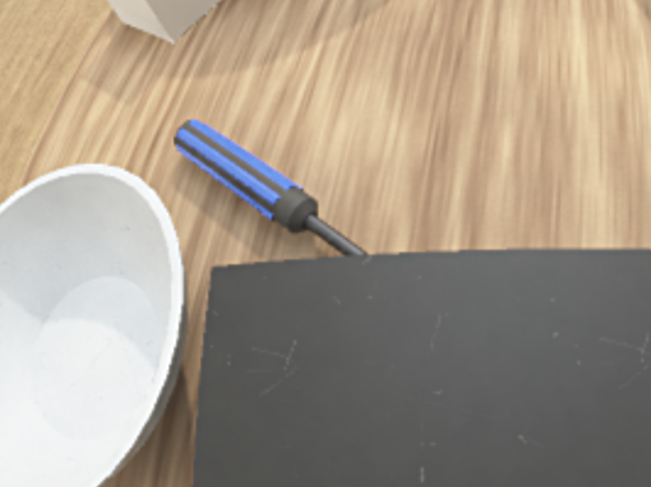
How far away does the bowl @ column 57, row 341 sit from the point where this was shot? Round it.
18 centimeters.
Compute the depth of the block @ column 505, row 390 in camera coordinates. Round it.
11 centimeters.
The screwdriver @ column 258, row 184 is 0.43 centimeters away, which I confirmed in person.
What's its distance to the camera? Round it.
Roughly 17 centimeters. The 0.43 centimeters figure must have the wrong number or unit.
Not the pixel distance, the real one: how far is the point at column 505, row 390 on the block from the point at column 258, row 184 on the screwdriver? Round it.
10 centimeters.
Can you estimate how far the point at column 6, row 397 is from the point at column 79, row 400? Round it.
3 centimeters.
